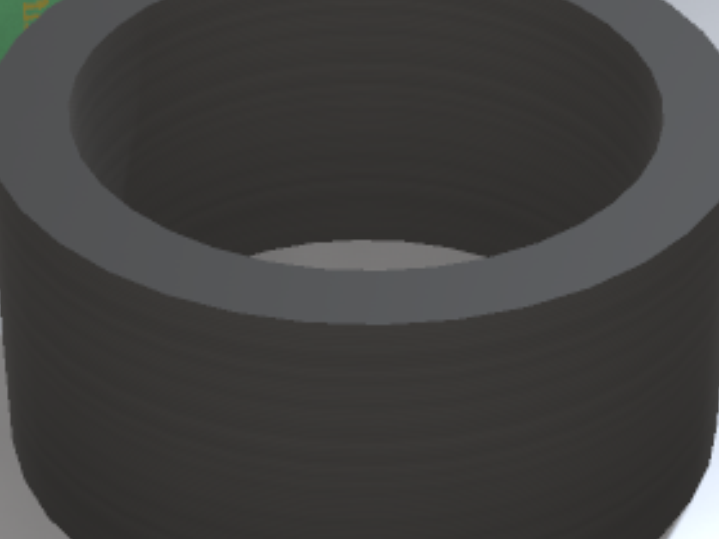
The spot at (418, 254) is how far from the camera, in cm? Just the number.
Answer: 39.4
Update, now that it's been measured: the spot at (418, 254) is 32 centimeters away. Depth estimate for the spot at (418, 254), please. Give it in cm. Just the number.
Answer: 32
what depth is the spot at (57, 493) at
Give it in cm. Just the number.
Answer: 27.6
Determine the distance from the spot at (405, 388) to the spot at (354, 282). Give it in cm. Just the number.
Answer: 1.1
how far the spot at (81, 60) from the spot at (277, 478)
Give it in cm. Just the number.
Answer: 5.4
